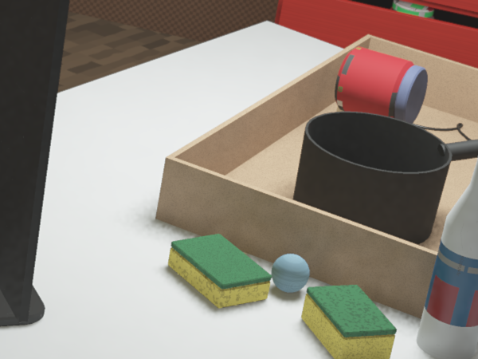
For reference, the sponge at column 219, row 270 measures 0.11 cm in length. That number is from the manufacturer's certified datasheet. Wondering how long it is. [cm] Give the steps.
0.11 cm can't be right, so I'll go by the picture.
Depth ≈ 164.3 cm
Endpoints: (180, 240), (257, 301)
Apparent size = √((257 - 180)² + (301 - 240)²) = 98 px
Focal length ≈ 1600 px
Physical size = depth · apparent size / focal length = 164.3 · 98 / 1600 = 10.1 cm
